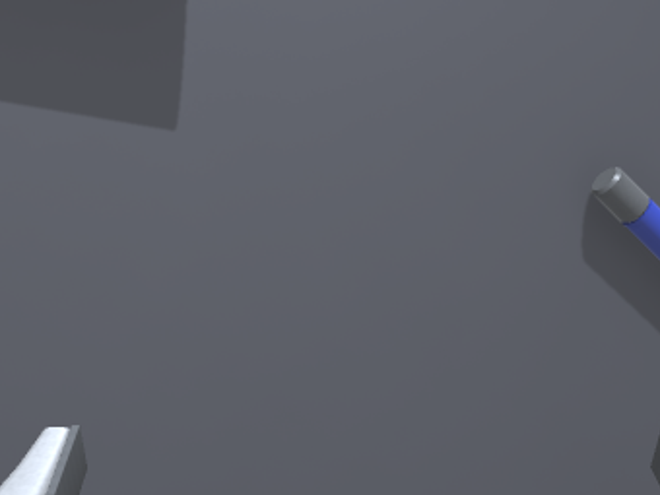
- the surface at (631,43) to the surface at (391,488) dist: 0.146 m
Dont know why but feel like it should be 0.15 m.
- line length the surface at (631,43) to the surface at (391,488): 0.146 m
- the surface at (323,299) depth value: 0.232 m
